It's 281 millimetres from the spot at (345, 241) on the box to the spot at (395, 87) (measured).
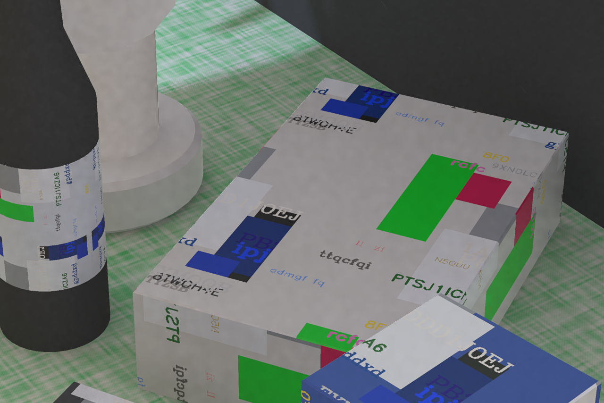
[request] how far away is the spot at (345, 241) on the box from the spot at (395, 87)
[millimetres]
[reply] 281
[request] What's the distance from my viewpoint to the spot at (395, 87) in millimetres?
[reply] 1249
